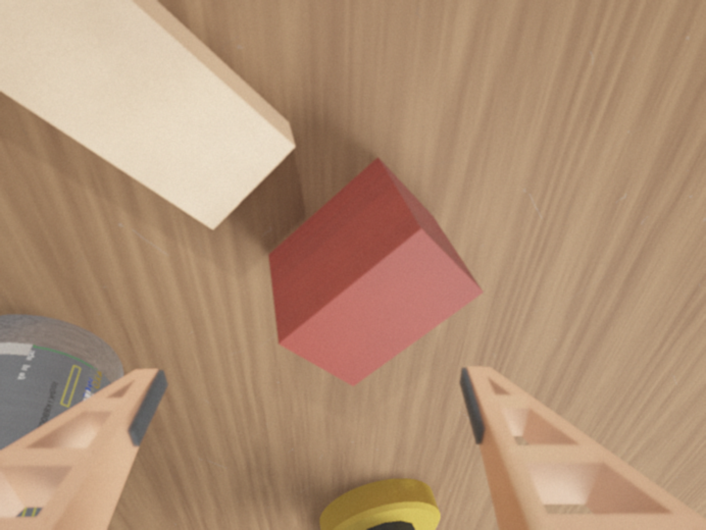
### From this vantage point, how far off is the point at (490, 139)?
174 millimetres

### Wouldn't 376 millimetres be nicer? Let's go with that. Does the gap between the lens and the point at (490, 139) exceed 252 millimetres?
No

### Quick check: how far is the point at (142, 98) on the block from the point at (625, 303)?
258 millimetres

